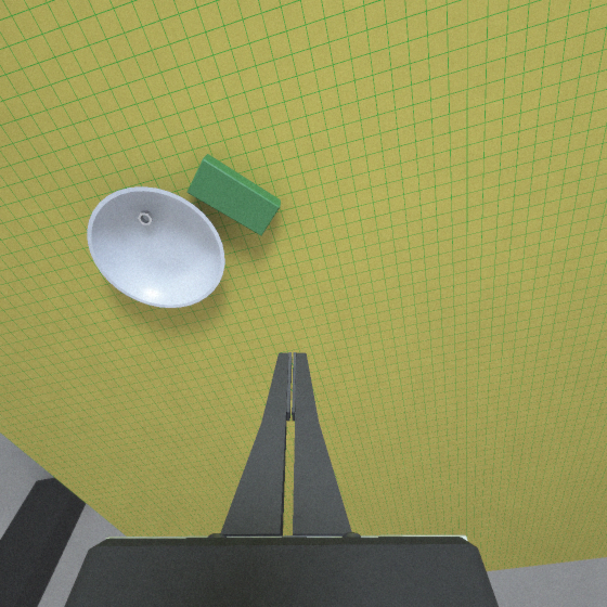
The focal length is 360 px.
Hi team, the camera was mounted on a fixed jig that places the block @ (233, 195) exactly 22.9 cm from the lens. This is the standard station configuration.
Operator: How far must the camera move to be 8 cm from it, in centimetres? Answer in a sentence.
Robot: That would be 14.9 cm.
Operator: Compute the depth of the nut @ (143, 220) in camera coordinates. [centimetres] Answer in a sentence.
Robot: The nut @ (143, 220) is at a depth of 24.6 cm.
